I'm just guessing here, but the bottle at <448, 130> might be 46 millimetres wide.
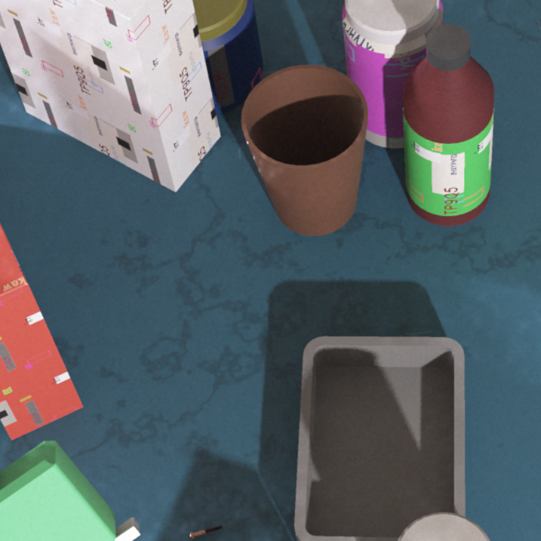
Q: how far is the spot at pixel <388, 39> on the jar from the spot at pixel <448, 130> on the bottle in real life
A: around 83 millimetres
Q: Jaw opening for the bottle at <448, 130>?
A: around 63 millimetres
